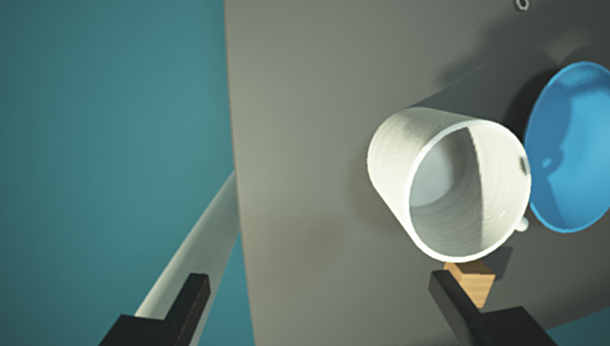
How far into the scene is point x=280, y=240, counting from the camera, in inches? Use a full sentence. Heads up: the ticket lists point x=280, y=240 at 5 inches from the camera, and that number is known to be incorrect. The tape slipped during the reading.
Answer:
The distance from the camera to point x=280, y=240 is 12 inches.
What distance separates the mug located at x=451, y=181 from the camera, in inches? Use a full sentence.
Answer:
Seen from the camera, the mug located at x=451, y=181 lies at a depth of 11 inches.
